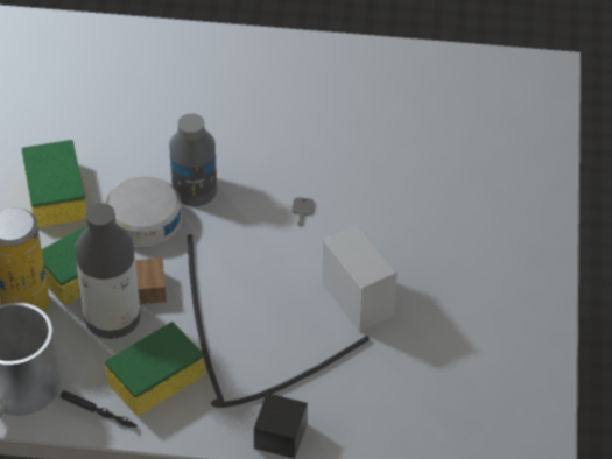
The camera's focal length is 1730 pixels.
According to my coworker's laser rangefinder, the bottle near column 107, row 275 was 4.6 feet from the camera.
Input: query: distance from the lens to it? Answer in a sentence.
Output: The range from the camera to the bottle near column 107, row 275 is 4.6 feet.
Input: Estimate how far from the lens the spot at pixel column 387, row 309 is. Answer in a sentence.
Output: The spot at pixel column 387, row 309 sits 4.8 feet from the camera.
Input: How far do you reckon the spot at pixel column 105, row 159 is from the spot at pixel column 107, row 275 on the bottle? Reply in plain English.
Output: Straight-line distance, the spot at pixel column 107, row 275 on the bottle to the spot at pixel column 105, row 159: 0.7 feet.
